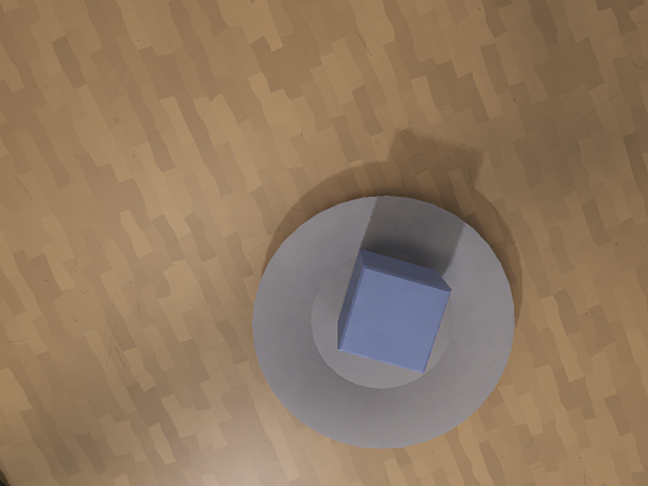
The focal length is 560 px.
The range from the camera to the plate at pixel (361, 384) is 13 inches.
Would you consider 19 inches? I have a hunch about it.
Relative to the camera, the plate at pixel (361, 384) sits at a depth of 13 inches.
